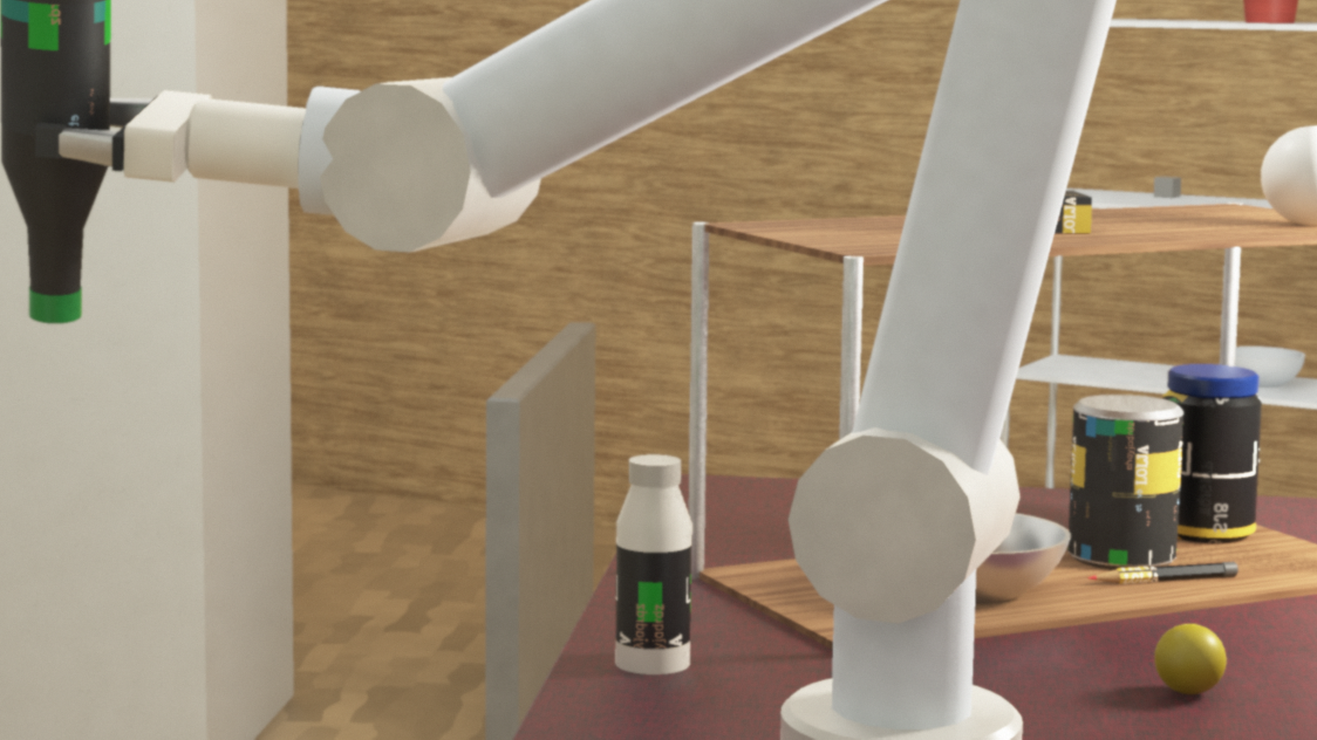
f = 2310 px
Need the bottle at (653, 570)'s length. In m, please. 0.13 meters.
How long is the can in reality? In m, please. 0.12 meters.
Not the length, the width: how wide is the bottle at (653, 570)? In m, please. 0.04 meters.
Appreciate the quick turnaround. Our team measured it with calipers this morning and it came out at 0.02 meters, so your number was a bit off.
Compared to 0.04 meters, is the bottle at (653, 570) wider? No.
